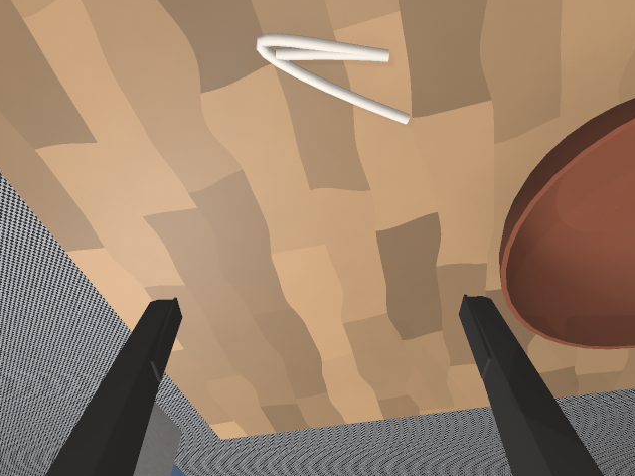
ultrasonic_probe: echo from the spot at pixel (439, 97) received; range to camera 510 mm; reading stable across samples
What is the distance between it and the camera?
510 mm

